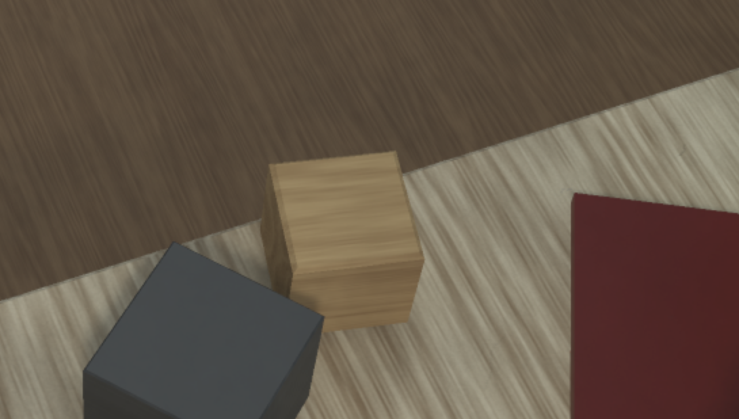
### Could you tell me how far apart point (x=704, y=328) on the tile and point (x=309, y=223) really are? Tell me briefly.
11.1 centimeters

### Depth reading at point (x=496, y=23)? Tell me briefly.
Close to 168.2 centimeters.

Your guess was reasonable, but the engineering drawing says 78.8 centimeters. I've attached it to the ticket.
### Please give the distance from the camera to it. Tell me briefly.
Depth: 78.8 centimeters.

